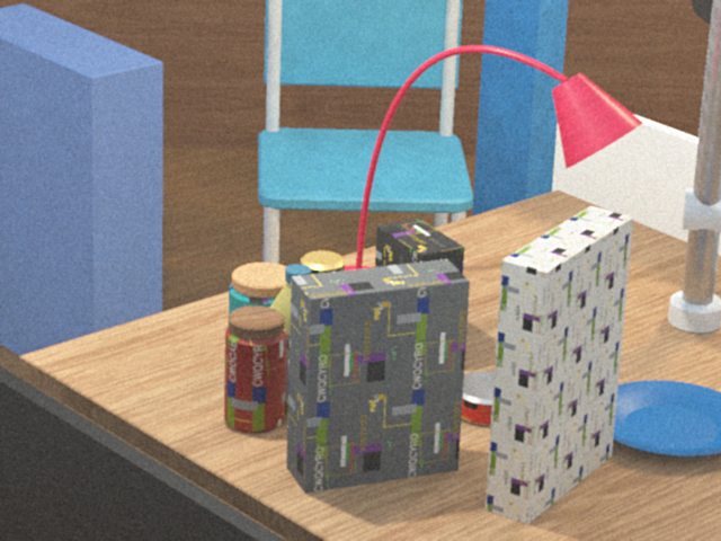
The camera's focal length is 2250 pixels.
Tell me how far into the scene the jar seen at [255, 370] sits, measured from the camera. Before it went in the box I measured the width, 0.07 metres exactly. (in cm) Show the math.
Physical span = 7.0 cm (from the question)
Opposite edges: (224, 368), (285, 370)
Span in pixels = sqrt((285 - 224)^2 + (370 - 368)^2) = 61 px
Distance from the camera = focal length * physical span / span in pixels = 2250 * 7.0 / 61 = 258.2 cm
